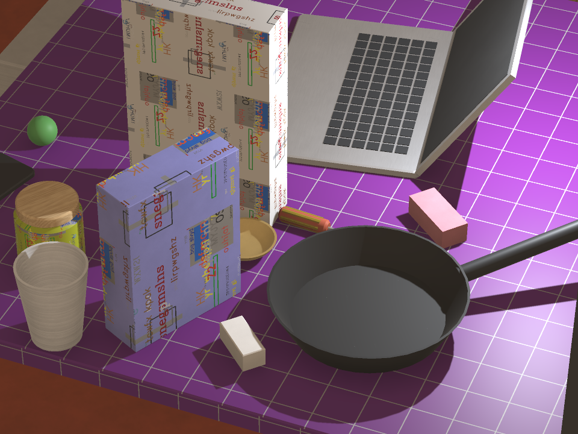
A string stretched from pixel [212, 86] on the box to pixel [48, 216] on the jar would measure 0.25 m.
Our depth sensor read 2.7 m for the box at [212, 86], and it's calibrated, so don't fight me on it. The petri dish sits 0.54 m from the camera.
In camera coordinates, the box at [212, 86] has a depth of 2.7 m.
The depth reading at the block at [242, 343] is 2.6 m.
